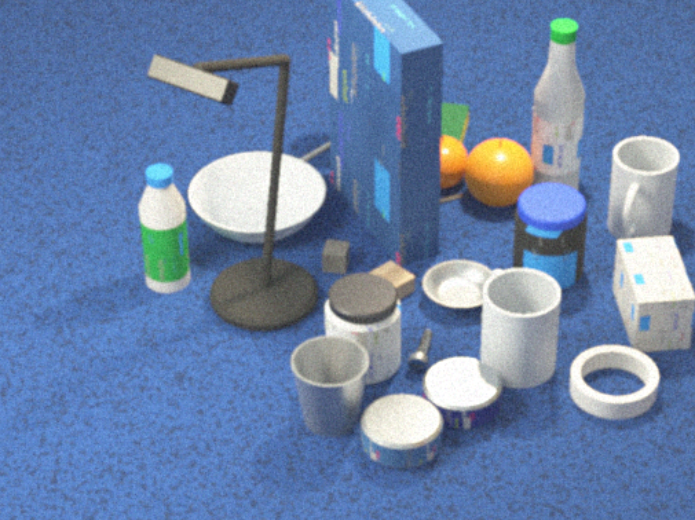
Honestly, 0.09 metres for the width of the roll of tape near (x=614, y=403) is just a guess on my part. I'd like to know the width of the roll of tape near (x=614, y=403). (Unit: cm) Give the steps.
Depth ≈ 221.4 cm
Opposite edges: (572, 378), (657, 386)
Apparent size = √((657 - 572)² + (386 - 378)²) = 85 px
Focal length ≈ 2050 px
Actual size = depth × apparent size / focal length = 221.4 × 85 / 2050 = 9.2 cm
